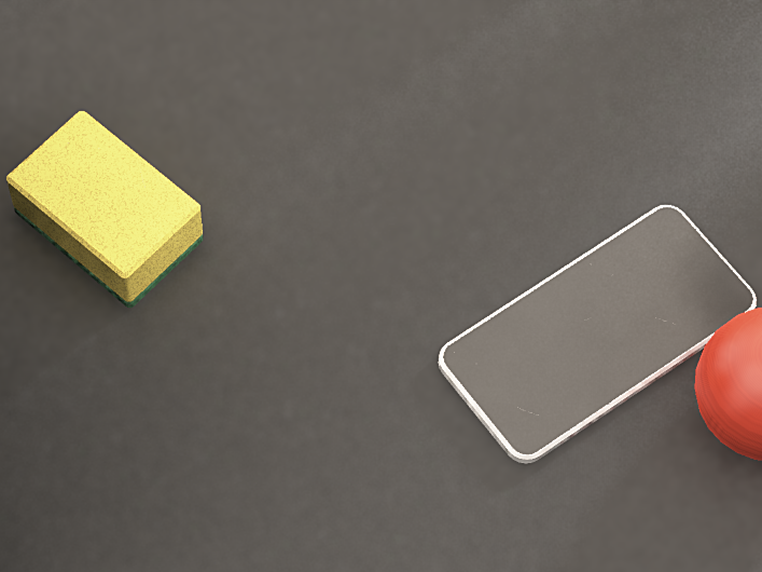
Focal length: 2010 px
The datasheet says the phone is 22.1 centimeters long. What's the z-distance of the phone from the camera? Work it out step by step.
Physical span ≈ 22.1 cm, as given
Opposite edges: (475, 412), (716, 250)
Span in the image = sqrt((716 - 475)^2 + (412 - 250)^2) = 290 px
Depth = focal length * physical span / span in the image = 2010 * 22.1 / 290 = 153.2 cm
